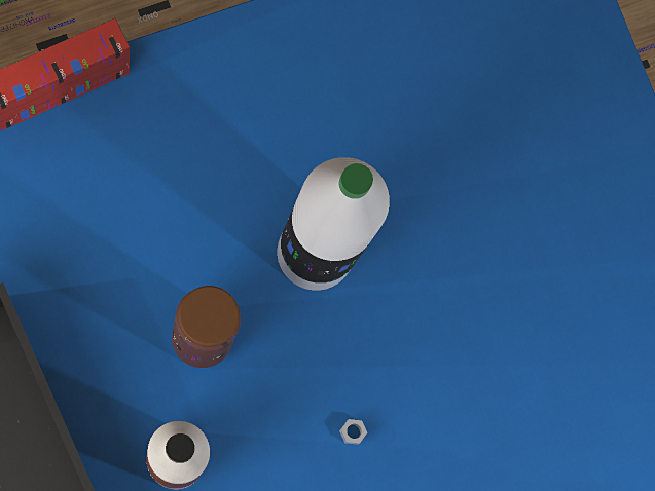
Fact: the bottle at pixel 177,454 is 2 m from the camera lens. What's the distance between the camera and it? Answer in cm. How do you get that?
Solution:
Distance = 200.0 cm, as given
So the depth is 200.0 cm.
